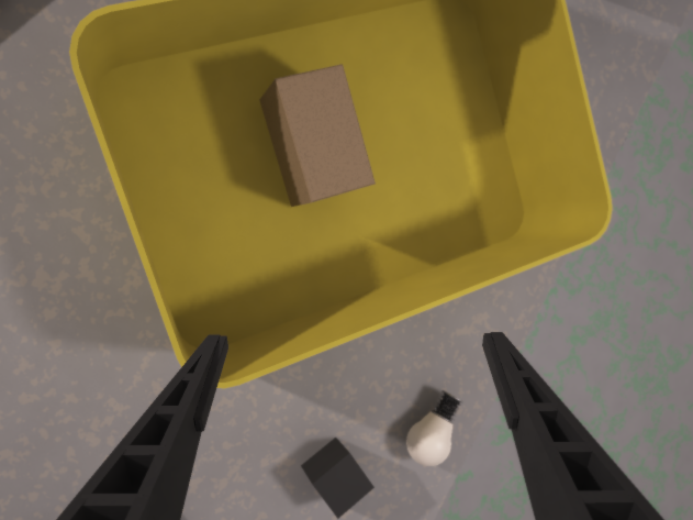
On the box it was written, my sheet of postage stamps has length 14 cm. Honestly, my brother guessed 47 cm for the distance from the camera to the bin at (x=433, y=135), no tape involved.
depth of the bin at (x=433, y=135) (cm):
39
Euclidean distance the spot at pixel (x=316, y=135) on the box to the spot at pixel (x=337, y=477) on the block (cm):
21
